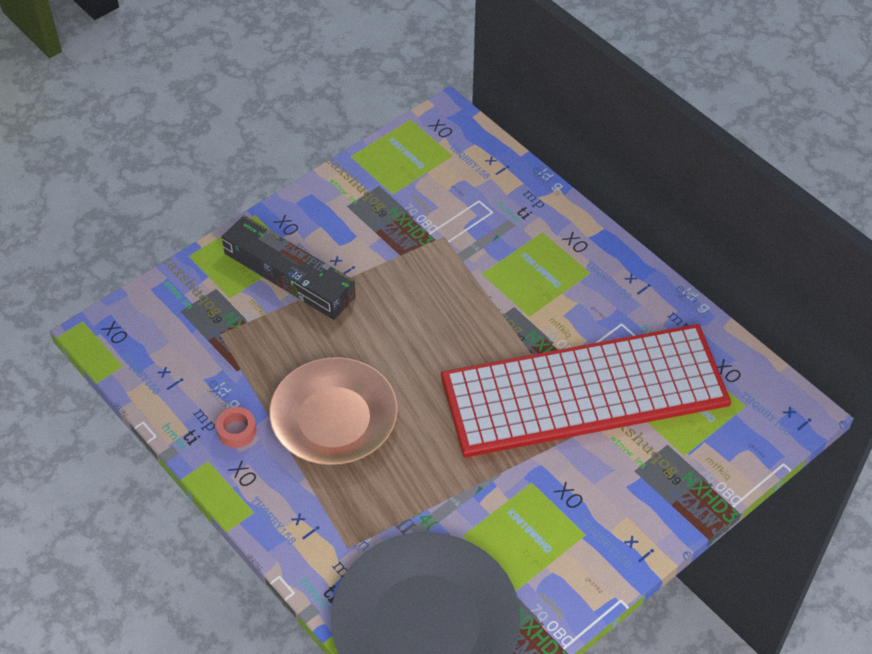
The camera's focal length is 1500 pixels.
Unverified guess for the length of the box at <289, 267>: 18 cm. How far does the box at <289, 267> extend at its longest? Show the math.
Distance from the camera ≈ 206.4 cm
Edges: (228, 229), (349, 303)
Size in the image = √((349 - 228)² + (303 - 229)²) = 142 px
Real size = distance from the camera × size in the image / focal length = 206.4 × 142 / 1500 = 19.5 cm
